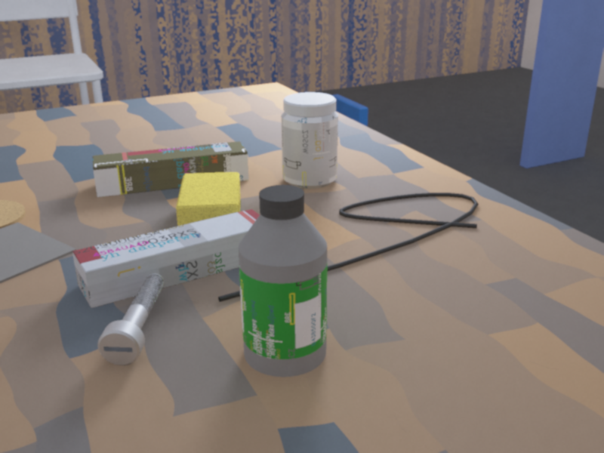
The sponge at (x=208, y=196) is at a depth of 668 millimeters.
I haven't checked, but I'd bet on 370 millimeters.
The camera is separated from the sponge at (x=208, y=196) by 668 millimeters.
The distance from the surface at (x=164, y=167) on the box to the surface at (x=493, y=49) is 4029 millimeters.
